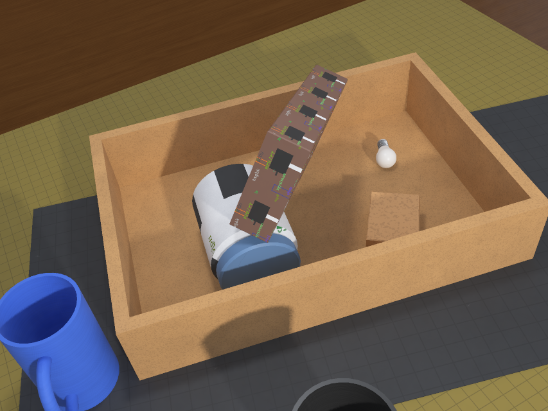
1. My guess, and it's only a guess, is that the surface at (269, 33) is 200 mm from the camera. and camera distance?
2083 mm.
